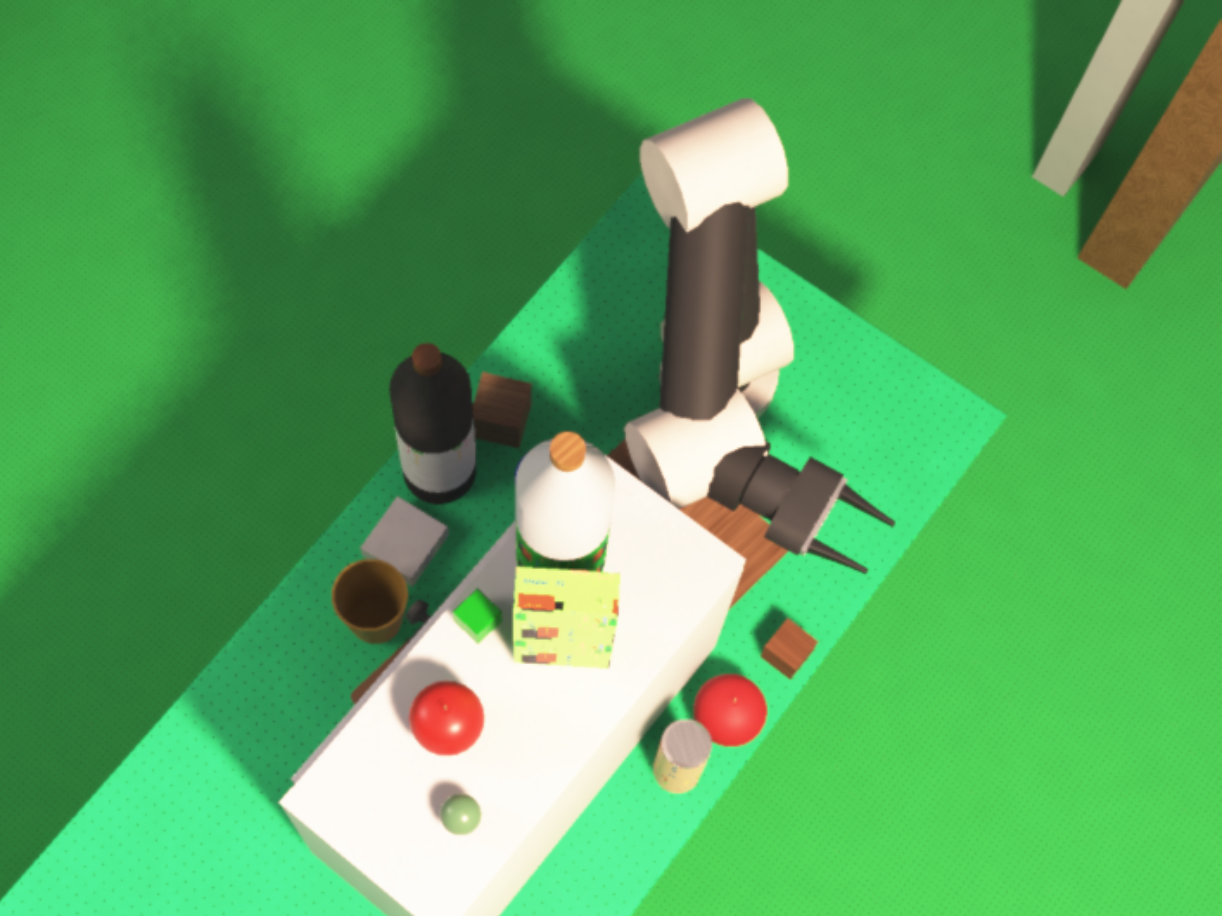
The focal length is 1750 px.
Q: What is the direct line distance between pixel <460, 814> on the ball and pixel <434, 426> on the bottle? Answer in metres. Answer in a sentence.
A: The segment joining pixel <460, 814> on the ball and pixel <434, 426> on the bottle has a length of 0.44 m.
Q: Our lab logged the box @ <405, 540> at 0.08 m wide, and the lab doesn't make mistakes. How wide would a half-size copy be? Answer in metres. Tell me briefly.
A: Going by the figure you gave, it's 0.04 m.
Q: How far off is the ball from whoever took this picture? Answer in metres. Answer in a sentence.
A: The distance from the camera to the ball is 1.78 m.
